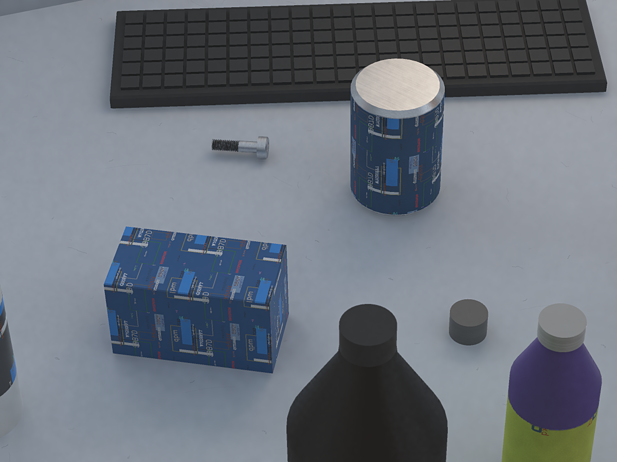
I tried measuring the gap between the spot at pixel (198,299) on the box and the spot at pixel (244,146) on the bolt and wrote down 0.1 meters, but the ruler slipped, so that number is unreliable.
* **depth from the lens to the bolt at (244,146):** 1.46 meters.
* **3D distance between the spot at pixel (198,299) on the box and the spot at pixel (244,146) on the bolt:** 0.25 meters.
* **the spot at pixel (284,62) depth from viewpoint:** 1.54 meters.
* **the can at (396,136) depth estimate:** 1.35 meters.
